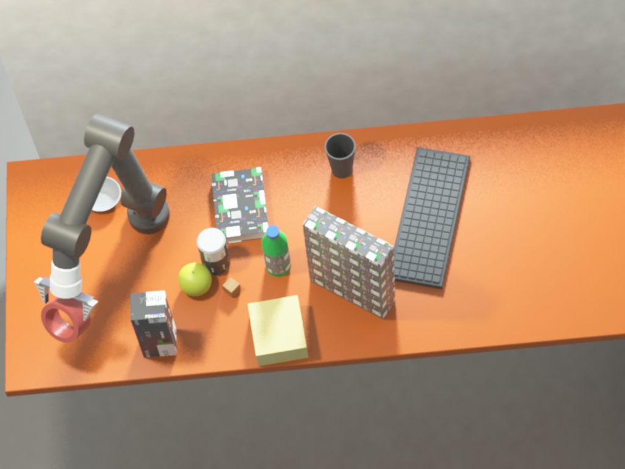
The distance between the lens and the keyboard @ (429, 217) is 4.1 metres.
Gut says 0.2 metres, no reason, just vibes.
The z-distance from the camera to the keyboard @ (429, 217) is 4.1 metres.
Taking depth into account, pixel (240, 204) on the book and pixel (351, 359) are 0.5 metres apart.
